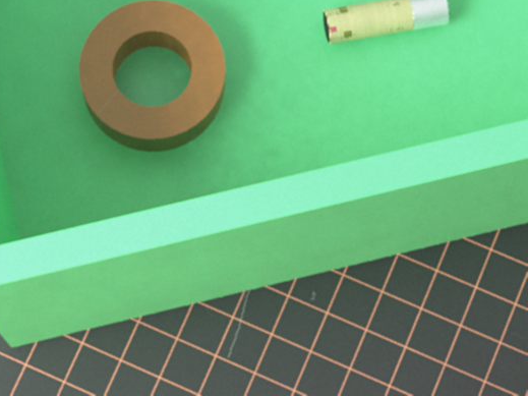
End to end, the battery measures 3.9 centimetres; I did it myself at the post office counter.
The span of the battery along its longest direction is 3.9 centimetres.
